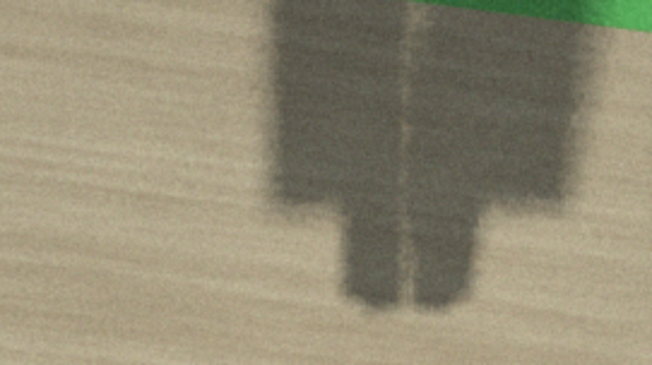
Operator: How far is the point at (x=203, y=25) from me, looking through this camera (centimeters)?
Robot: 16.5 centimeters
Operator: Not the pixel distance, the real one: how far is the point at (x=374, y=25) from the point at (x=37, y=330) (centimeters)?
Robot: 7.1 centimeters
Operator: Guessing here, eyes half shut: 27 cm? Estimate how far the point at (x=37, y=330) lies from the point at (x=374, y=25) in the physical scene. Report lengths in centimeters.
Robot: 7.1 centimeters
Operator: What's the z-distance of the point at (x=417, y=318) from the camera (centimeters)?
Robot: 17.2 centimeters
